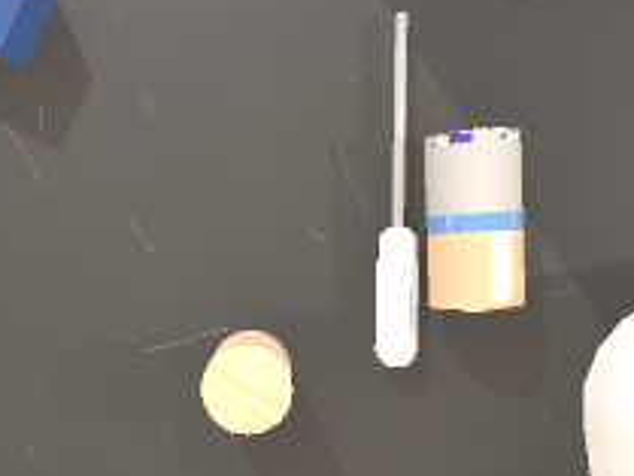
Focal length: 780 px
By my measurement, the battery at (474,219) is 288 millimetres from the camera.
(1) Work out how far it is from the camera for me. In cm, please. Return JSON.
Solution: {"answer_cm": 28.8}
